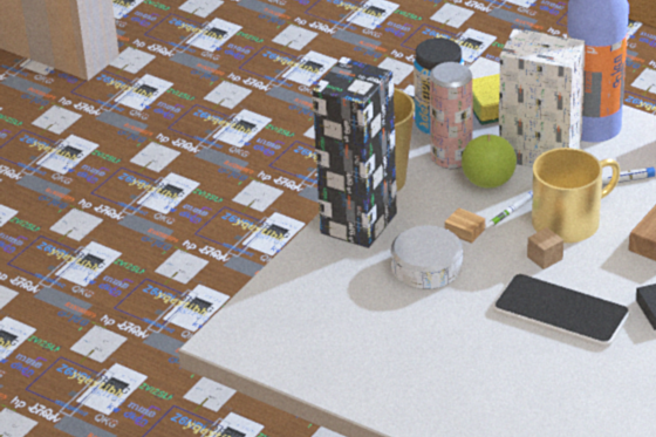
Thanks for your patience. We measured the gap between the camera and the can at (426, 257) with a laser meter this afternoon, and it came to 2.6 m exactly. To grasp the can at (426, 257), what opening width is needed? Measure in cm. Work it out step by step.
Distance = 260.0 cm (given)
Edges: (391, 257), (462, 257)
Size in the image = 462 − 391 = 71 px
Focal length ≈ 2090 px
Physical size = distance × size in the image ÷ focal length = 260.0 × 71 ÷ 2090 = 8.8 cm
